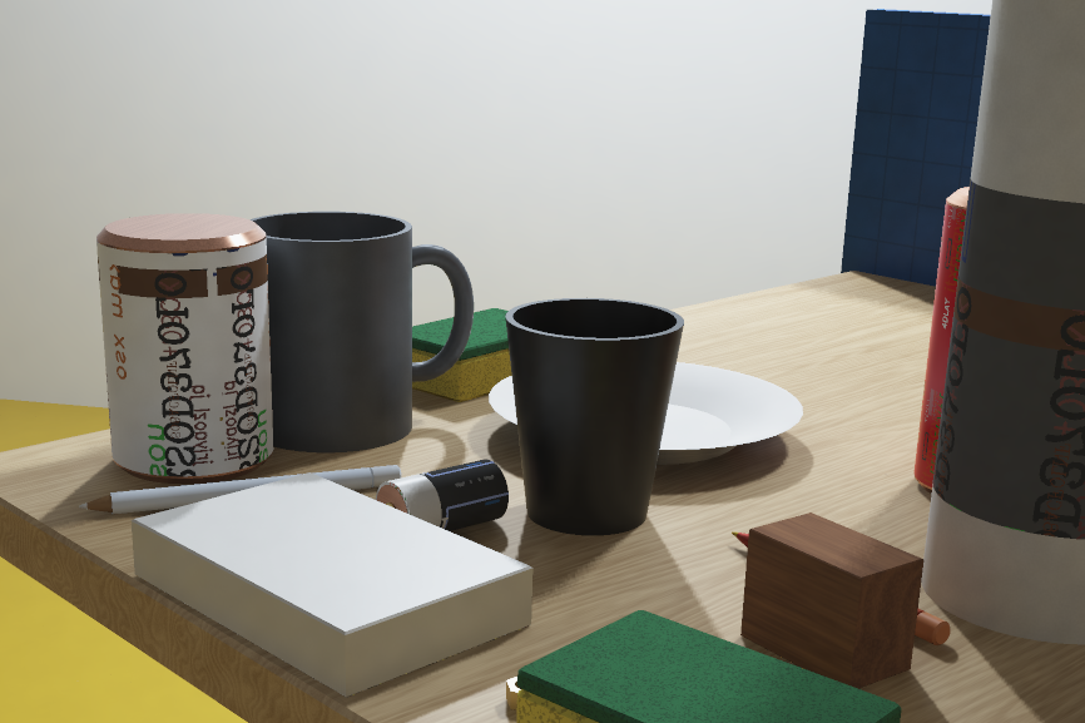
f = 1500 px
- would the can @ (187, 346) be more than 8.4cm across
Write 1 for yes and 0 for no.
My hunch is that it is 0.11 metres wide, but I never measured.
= 0
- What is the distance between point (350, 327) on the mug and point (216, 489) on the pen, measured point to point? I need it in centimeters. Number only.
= 10.6
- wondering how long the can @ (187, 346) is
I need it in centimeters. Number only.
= 12.2
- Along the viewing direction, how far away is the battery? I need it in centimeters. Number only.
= 60.8
